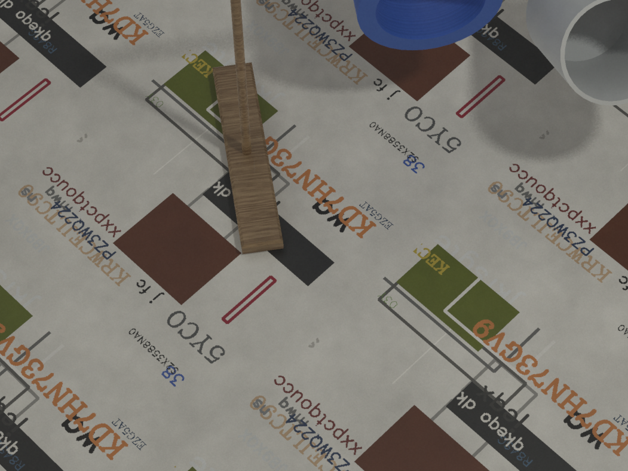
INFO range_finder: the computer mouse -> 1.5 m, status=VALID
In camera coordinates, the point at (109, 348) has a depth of 1.38 m.
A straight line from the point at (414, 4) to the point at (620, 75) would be 0.15 m long.
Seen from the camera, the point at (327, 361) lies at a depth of 1.37 m.
